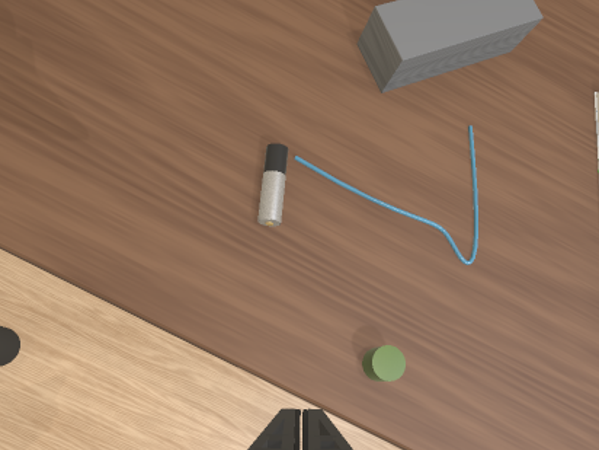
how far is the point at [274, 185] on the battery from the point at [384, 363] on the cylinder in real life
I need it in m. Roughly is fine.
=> 0.16 m
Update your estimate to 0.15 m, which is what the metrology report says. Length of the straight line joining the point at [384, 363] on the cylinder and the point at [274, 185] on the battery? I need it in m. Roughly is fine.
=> 0.15 m
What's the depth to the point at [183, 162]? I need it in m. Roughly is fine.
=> 0.4 m
